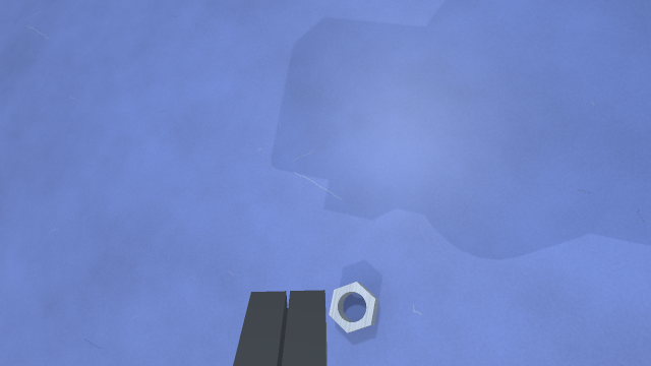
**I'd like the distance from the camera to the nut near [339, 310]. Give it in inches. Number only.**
6.1

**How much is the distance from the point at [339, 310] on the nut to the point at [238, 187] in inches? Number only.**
2.9

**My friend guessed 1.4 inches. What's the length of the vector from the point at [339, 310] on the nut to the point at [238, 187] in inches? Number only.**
2.9

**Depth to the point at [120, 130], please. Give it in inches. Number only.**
8.7

